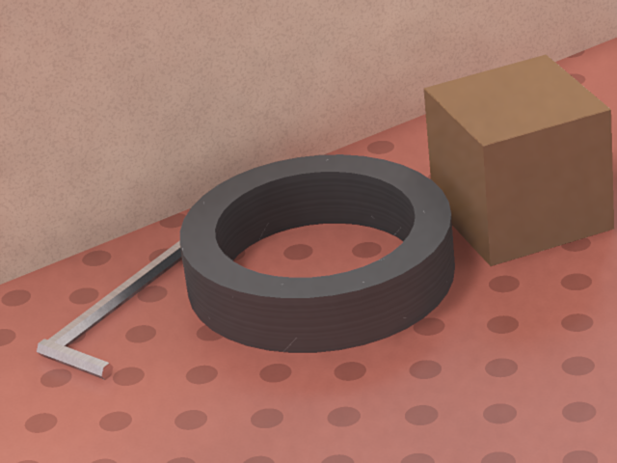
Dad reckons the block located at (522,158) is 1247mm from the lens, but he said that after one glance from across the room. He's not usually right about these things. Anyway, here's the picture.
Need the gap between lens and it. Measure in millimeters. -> around 777mm
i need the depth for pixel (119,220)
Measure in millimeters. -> around 838mm
